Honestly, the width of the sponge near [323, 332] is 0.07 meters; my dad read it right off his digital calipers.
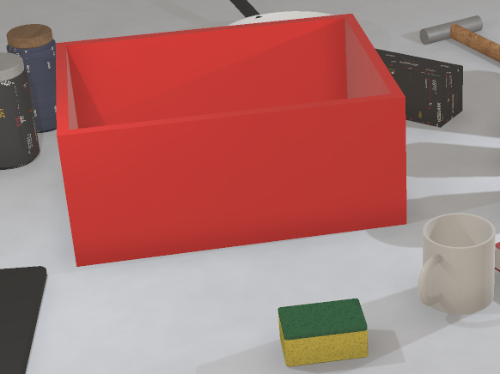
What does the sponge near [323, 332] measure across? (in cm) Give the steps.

Real size = 7.0 cm, as given
There's nothing to calculate: the width is 7.0 cm.
